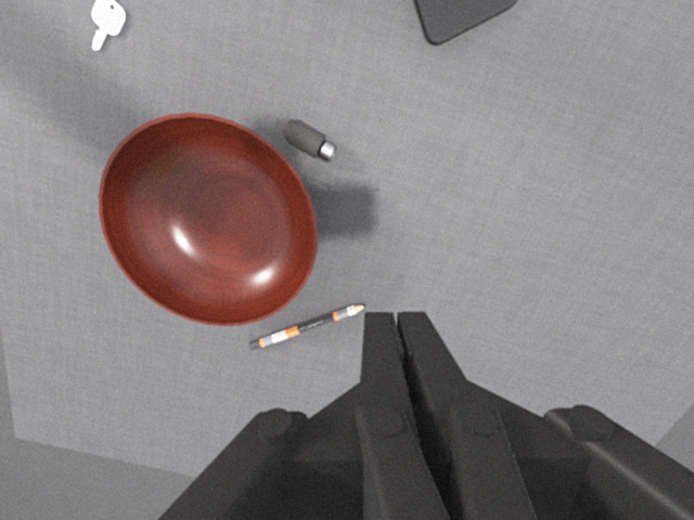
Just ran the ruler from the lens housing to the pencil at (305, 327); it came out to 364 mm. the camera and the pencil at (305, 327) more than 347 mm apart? Yes.
